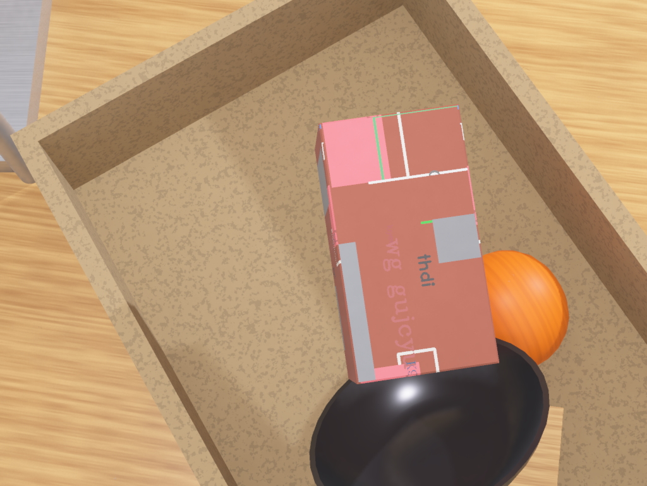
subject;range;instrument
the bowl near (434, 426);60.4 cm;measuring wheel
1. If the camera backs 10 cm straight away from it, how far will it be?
70.4 cm
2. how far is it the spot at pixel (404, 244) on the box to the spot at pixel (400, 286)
about 1.9 cm
